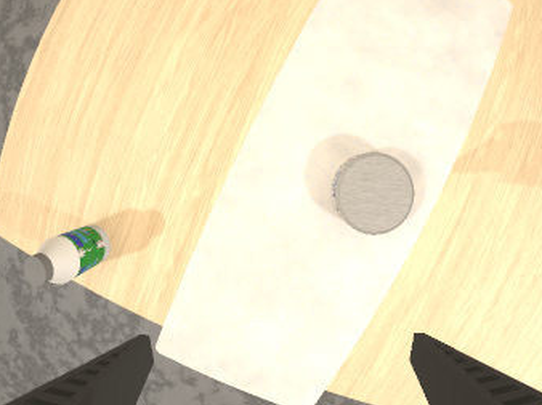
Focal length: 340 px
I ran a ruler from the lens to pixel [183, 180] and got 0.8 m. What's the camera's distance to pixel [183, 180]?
0.8 m
